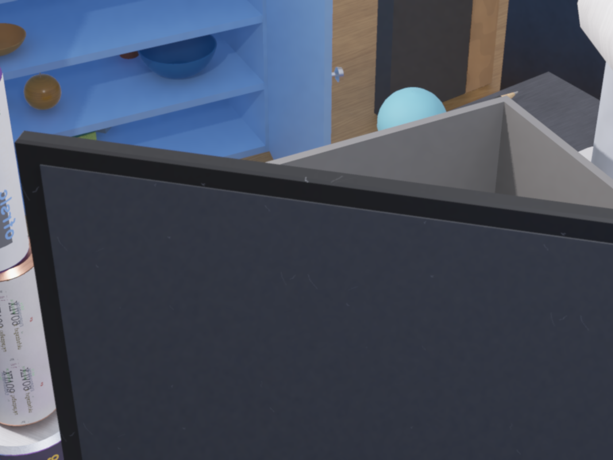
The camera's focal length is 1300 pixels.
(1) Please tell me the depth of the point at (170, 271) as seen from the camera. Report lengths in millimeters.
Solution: 483 mm
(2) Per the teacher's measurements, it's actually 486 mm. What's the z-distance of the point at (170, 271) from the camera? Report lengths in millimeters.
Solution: 486 mm
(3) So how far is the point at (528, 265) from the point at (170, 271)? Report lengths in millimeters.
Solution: 133 mm
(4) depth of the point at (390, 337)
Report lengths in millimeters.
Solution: 479 mm
